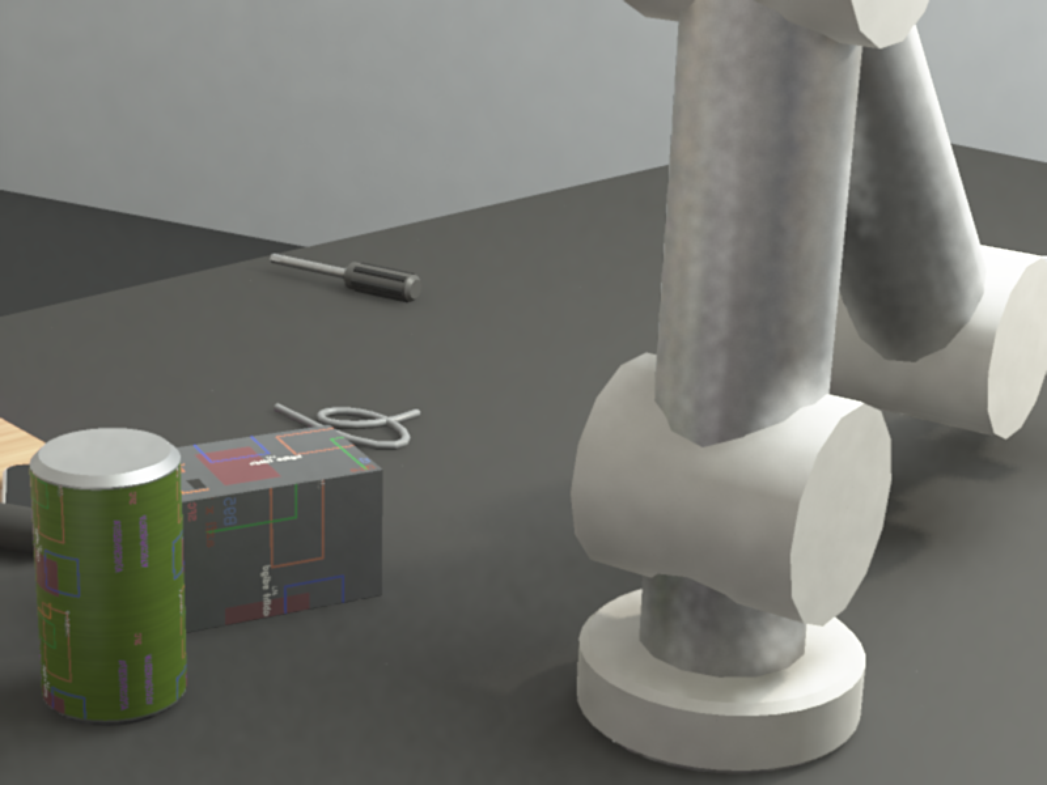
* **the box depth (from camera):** 100cm
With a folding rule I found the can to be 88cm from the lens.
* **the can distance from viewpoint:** 88cm
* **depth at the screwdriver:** 154cm
